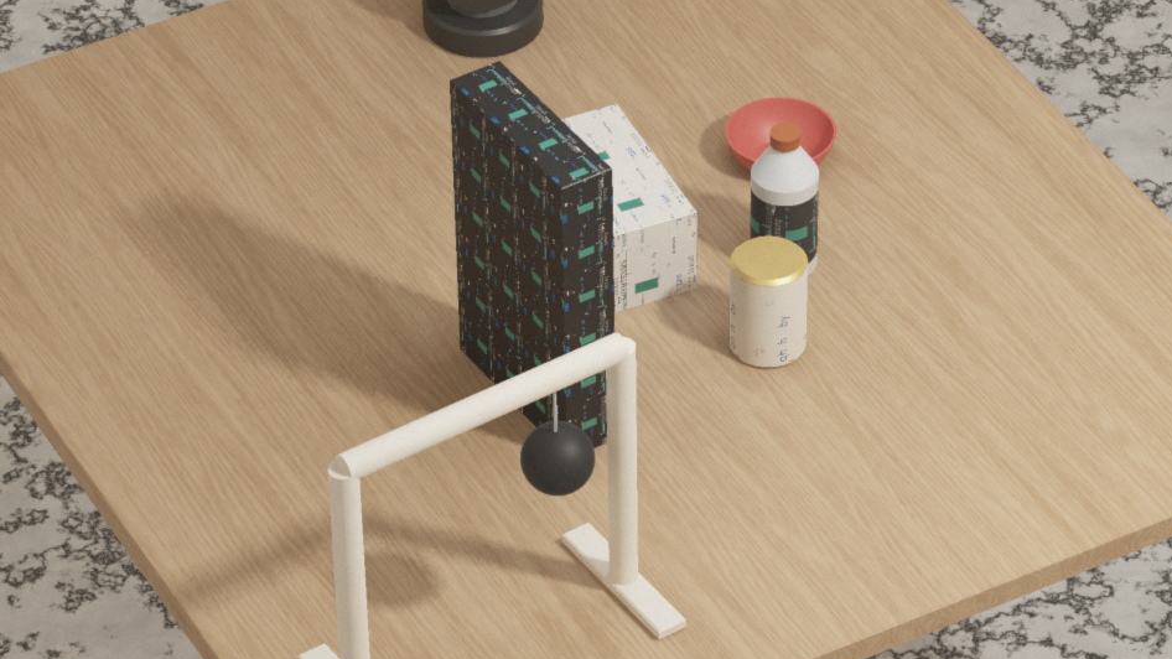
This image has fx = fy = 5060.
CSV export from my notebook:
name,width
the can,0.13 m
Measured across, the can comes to 0.13 m.
